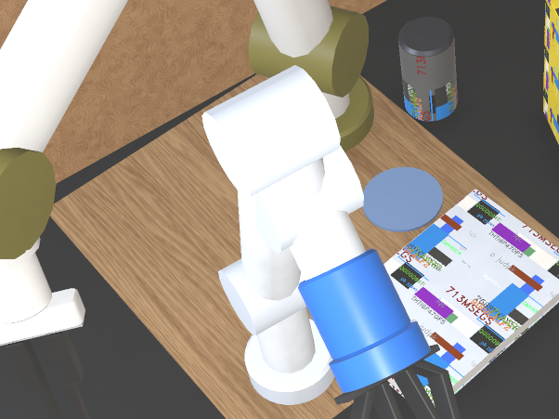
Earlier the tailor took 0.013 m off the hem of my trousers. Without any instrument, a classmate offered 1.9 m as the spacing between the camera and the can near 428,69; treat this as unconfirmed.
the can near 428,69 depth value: 1.58 m
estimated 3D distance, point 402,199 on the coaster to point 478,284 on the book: 0.16 m
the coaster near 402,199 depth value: 1.58 m
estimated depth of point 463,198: 1.55 m
